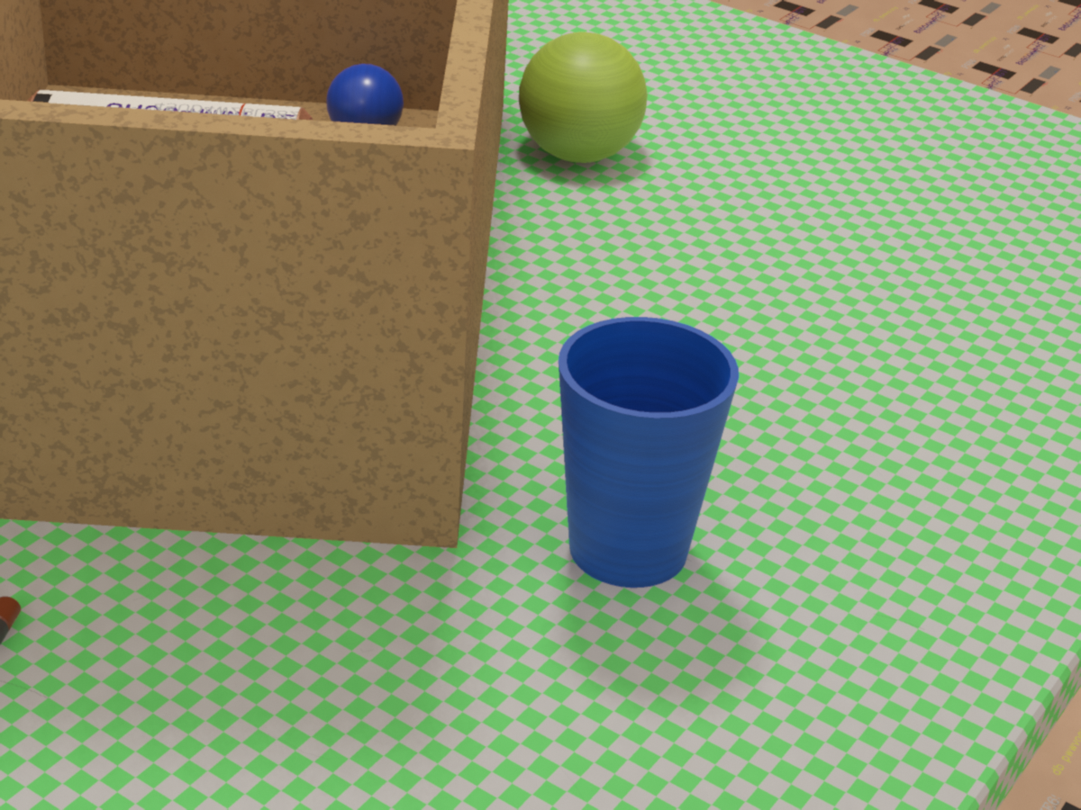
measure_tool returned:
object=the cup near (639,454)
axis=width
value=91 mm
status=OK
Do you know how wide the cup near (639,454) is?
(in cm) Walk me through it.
True span = 9.1 cm, as given
So the width is 9.1 cm.
